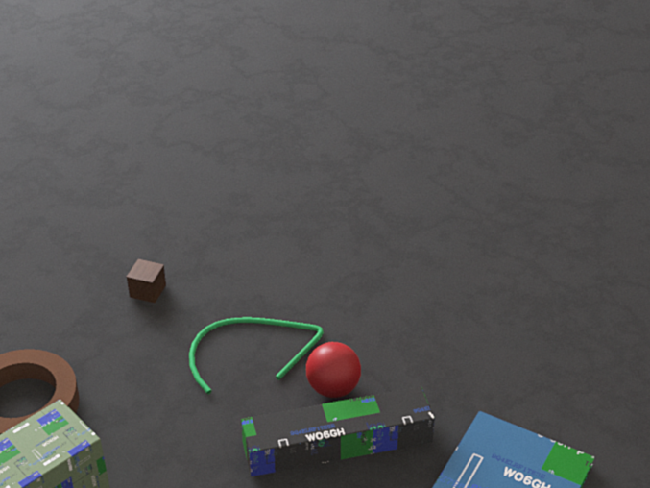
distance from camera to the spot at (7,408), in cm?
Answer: 114.7 cm
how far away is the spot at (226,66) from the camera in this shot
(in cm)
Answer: 166.1 cm
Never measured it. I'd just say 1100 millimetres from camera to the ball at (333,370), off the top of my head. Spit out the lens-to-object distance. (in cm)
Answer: 112.3 cm
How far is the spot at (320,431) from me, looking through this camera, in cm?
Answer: 107.6 cm
